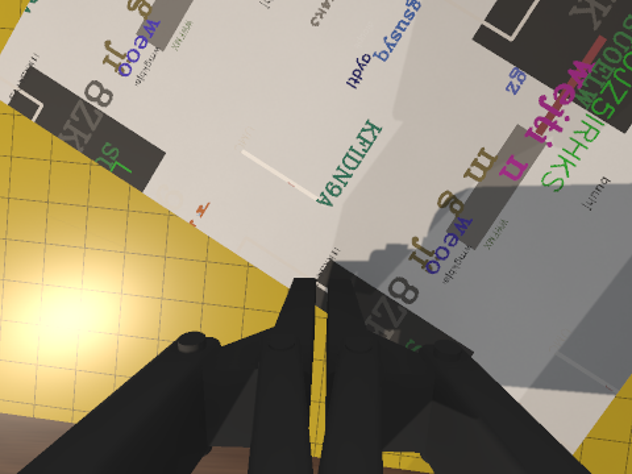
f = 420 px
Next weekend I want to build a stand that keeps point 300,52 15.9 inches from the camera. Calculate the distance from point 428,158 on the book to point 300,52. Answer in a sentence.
Going straight from point 428,158 on the book to point 300,52 covers 1.8 inches.
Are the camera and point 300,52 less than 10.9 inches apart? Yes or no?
yes
